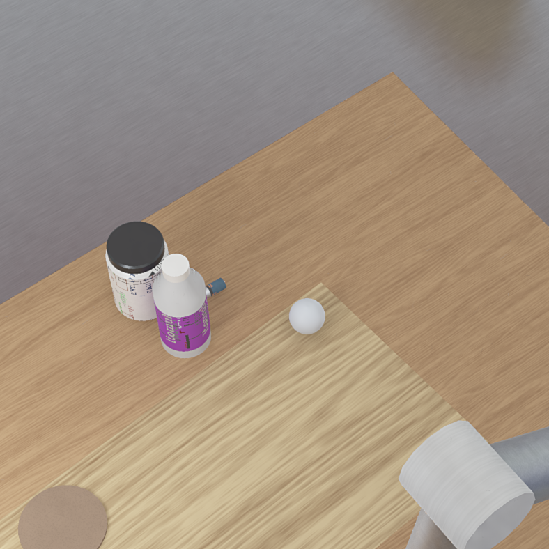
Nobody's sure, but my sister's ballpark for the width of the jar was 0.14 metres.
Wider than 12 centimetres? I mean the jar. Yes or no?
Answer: no
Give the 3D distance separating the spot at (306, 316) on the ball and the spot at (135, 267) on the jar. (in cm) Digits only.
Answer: 21
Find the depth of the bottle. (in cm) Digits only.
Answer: 191
